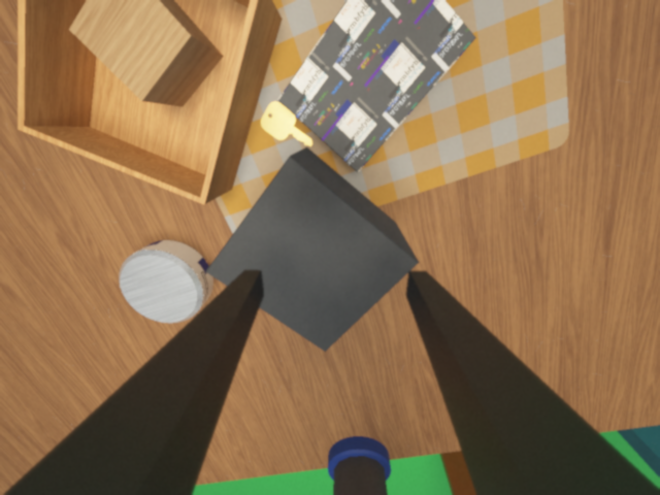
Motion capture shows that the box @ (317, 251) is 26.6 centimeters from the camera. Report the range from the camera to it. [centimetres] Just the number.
26.6
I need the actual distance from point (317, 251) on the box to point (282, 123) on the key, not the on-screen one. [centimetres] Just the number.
17.3
